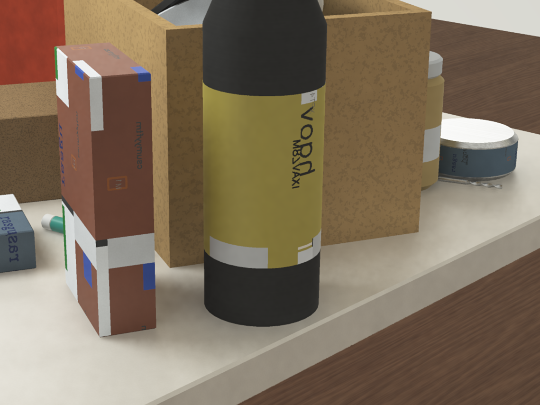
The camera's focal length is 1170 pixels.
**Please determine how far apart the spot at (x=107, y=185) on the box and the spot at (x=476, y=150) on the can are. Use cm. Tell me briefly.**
About 42 cm apart.

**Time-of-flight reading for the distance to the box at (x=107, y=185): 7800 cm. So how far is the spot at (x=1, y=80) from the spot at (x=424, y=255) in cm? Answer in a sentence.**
They're about 157 cm apart.

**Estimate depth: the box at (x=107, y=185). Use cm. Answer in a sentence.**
Roughly 69 cm. The 7800 cm figure must have the wrong number or unit.

